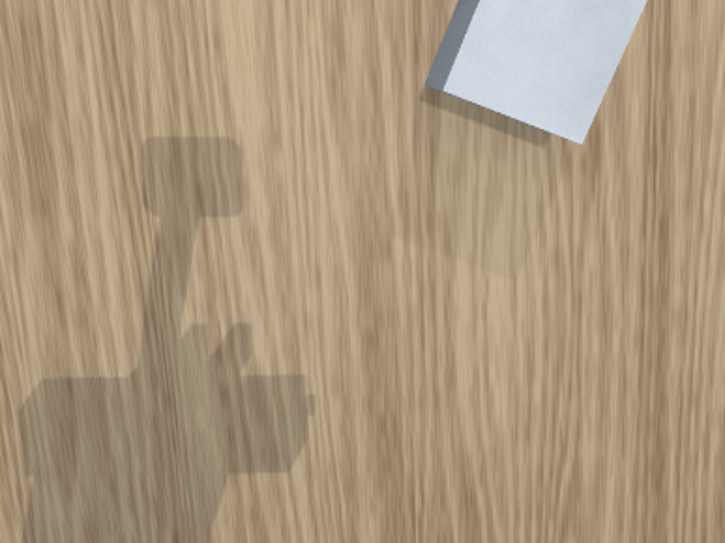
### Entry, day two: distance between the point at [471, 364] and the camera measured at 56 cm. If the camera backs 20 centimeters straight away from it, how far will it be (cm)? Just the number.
76

